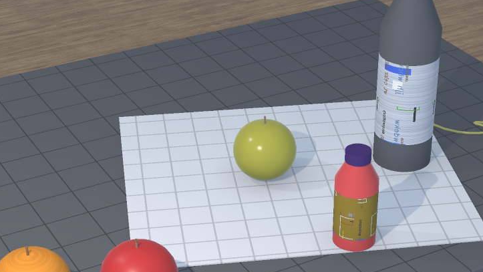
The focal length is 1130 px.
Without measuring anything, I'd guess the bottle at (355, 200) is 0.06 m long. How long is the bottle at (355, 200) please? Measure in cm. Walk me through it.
Depth ≈ 128.4 cm
Endpoints: (352, 251), (359, 143)
Size in the image = √((359 − 352)² + (251 − 143)²) = 108 px
Physical size = depth × size in the image / focal length = 128.4 × 108 / 1130 = 12.3 cm
